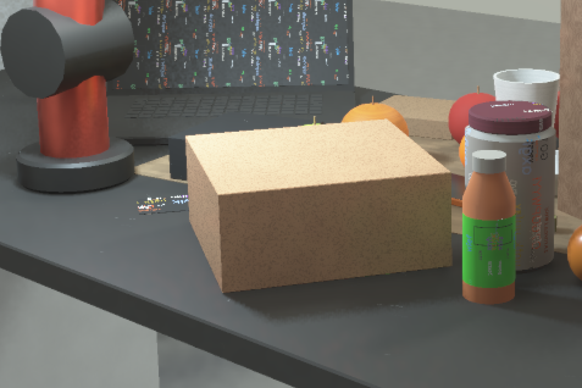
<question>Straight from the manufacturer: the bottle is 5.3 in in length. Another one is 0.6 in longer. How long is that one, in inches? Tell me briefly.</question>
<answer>That comes to 5.9 in.</answer>
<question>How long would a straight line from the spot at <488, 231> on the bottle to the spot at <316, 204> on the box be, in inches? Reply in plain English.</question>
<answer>Straight-line distance, the spot at <488, 231> on the bottle to the spot at <316, 204> on the box: 6.4 in.</answer>
